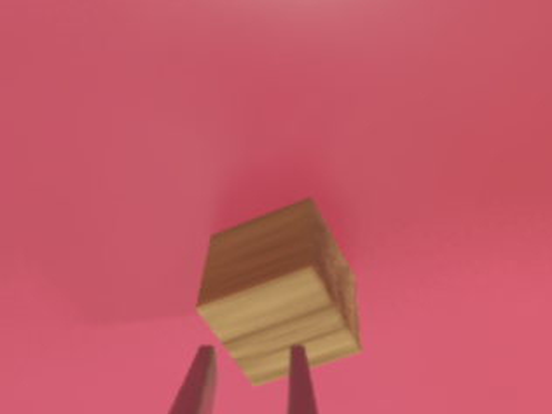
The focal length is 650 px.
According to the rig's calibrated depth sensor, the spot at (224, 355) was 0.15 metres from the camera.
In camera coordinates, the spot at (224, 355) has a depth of 0.15 metres.
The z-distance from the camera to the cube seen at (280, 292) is 0.11 metres.
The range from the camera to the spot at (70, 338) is 0.15 metres.
